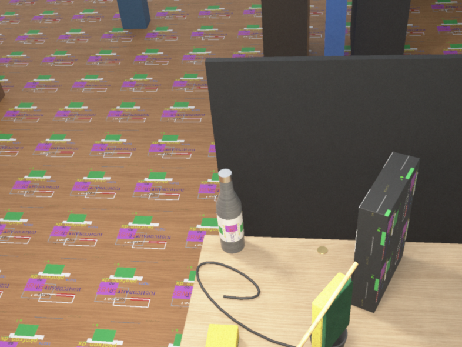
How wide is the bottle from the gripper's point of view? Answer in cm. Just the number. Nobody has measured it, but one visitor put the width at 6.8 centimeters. 5.7
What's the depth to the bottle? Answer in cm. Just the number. 136.4
